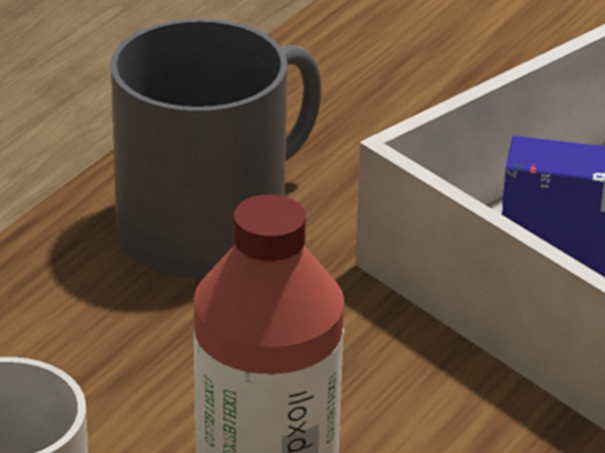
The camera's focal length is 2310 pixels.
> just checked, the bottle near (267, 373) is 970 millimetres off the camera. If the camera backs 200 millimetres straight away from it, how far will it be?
It works out to 1170 millimetres.
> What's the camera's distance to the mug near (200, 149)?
It's 1127 millimetres away.
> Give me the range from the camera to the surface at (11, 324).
That's 1137 millimetres.
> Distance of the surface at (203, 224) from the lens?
1153 millimetres.
